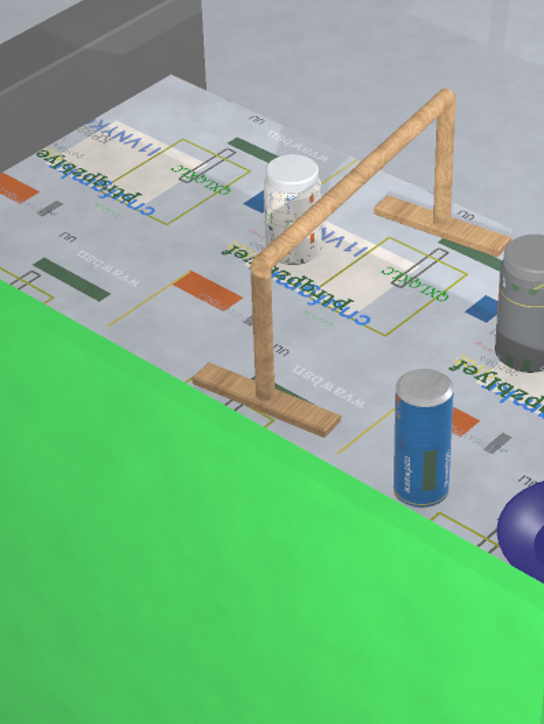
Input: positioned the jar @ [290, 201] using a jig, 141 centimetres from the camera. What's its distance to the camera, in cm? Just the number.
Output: 141
